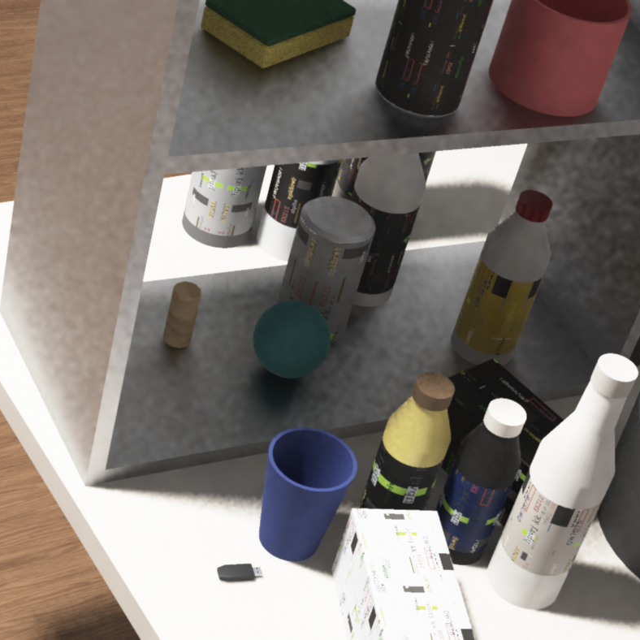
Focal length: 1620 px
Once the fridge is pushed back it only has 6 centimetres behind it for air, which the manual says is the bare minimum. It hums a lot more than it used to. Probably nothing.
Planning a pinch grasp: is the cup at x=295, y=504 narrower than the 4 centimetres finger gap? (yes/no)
no
